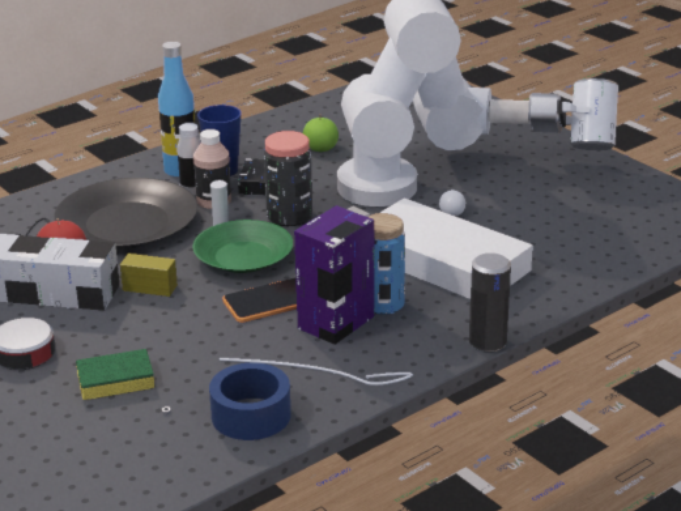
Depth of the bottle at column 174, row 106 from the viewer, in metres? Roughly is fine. Around 2.3 m
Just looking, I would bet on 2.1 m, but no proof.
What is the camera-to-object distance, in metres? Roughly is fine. Around 2.3 m
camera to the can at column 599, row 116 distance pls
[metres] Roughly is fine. Around 2.3 m
